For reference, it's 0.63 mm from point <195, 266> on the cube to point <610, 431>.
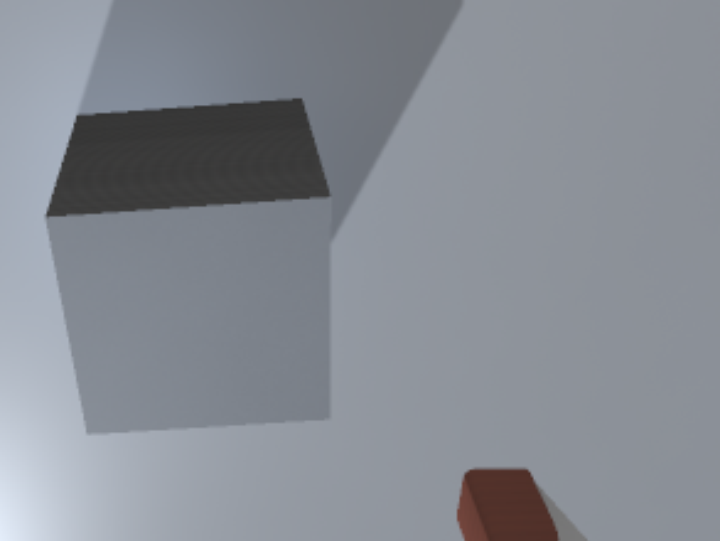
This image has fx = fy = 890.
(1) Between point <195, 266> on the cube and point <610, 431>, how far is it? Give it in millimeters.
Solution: That 0.63 mm doesn't fit this picture. I'd estimate 112 mm.
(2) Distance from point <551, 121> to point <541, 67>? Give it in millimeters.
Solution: 10 mm
